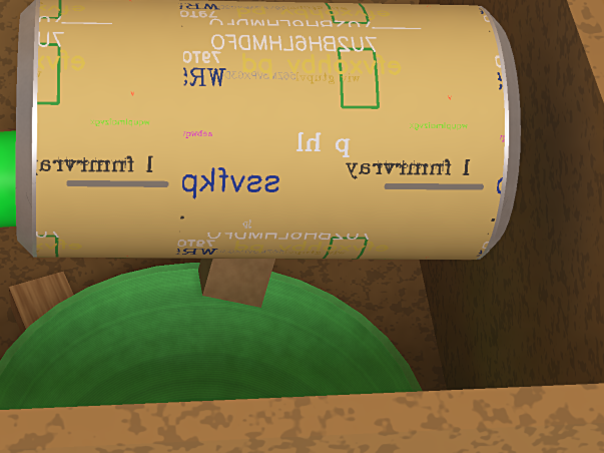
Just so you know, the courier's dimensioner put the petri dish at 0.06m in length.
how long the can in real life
0.121m
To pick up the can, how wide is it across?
0.064m
